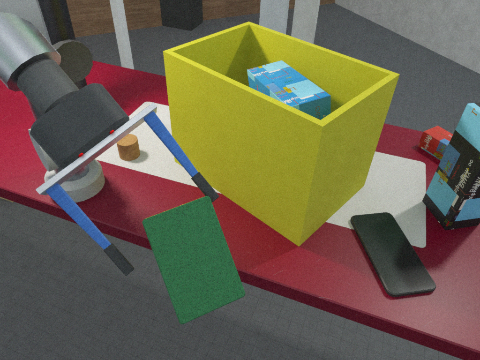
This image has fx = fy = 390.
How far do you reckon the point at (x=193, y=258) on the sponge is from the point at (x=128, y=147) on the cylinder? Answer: 42.4cm
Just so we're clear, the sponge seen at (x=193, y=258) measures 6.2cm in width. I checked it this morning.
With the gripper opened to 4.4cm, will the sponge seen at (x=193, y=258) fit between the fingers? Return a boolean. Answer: false
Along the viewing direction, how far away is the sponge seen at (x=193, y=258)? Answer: 34.1cm
